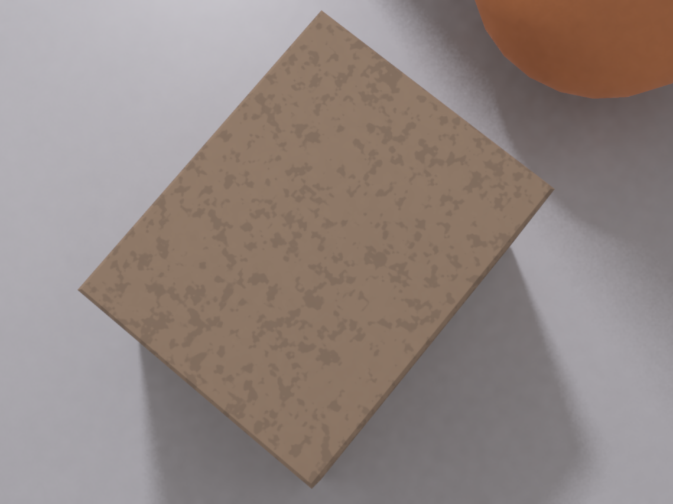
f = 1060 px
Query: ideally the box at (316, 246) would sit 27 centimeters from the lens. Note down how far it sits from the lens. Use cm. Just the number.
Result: 23.6
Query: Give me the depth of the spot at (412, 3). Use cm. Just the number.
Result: 31.9
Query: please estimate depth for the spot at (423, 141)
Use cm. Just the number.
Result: 24
